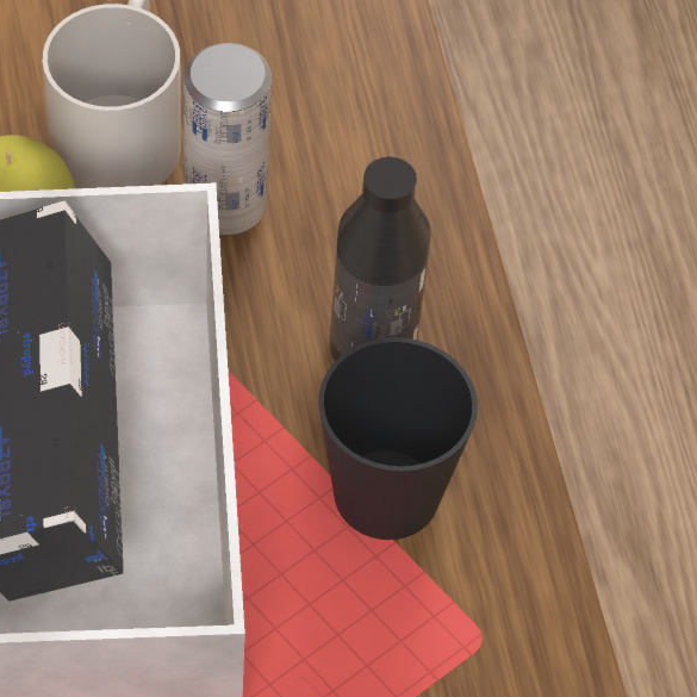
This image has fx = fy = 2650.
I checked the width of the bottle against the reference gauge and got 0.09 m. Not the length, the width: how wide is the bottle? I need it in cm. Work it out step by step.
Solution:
Physical size = 9.0 cm (from the question)
Answer: 9.0 cm
